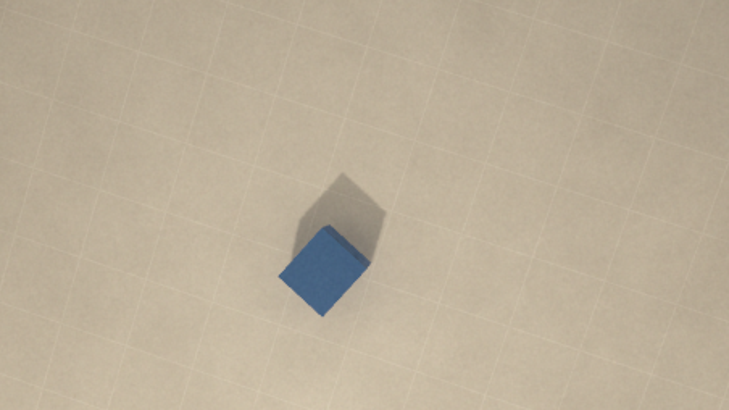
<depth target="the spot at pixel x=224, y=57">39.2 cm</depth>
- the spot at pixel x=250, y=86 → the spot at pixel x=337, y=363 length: 22 cm
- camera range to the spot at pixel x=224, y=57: 39.2 cm
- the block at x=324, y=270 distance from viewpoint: 35.9 cm
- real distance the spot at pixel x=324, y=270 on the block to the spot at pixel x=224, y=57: 17.7 cm
